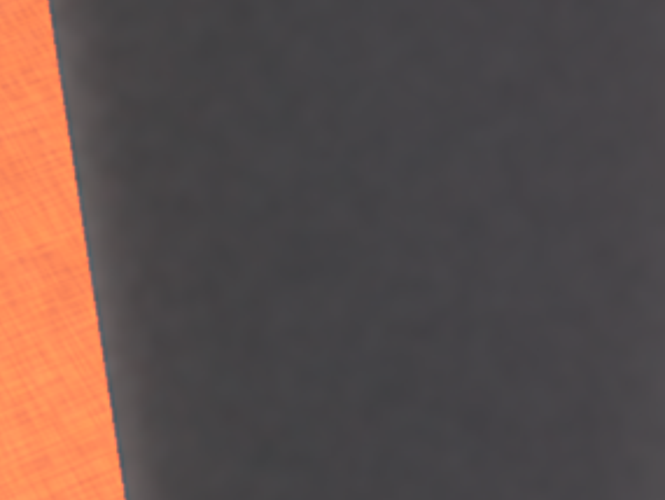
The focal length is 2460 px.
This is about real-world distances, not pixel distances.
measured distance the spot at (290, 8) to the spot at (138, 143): 1.2in.
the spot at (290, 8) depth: 9.6in.
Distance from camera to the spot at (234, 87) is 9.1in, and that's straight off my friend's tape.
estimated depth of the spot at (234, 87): 9.1in.
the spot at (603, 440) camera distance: 10.4in.
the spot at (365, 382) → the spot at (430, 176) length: 1.1in.
